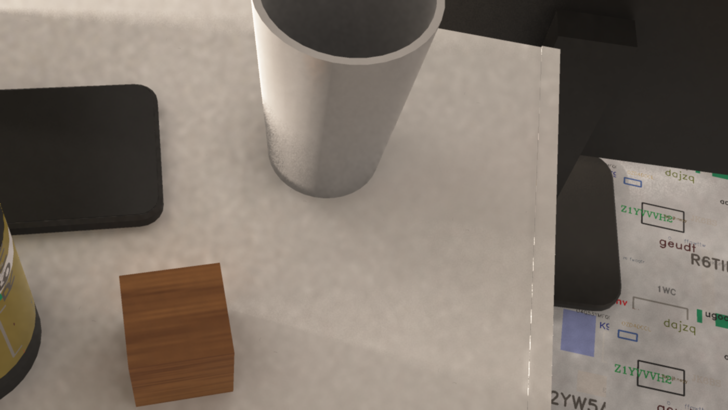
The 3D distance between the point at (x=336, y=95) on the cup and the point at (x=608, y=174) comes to 0.643m.
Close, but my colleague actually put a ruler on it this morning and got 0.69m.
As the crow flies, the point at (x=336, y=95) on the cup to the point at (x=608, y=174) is 0.69m.
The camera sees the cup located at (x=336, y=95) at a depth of 0.377m.
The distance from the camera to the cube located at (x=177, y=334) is 0.368m.
